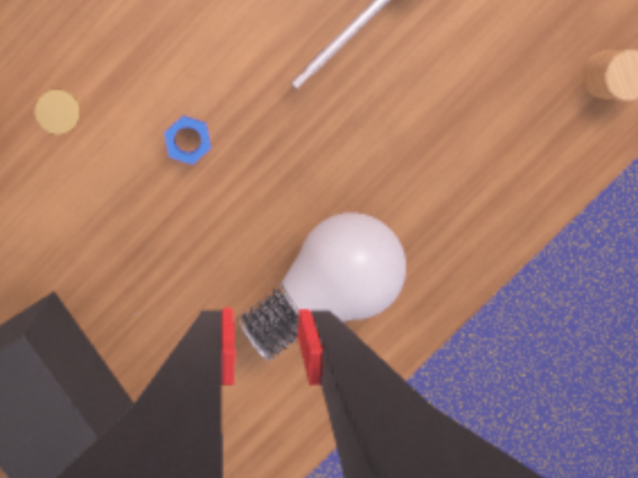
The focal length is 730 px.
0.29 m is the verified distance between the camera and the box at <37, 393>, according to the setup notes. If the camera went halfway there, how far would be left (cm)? 14.5 cm
